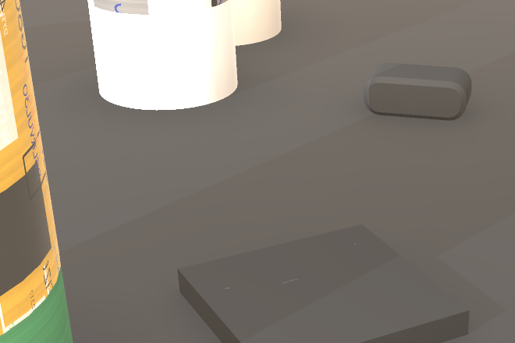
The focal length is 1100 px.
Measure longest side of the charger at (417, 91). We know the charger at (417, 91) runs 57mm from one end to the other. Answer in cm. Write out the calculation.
Actual size = 5.7 cm (given)
No estimate is needed, so the answer is 5.7 cm.
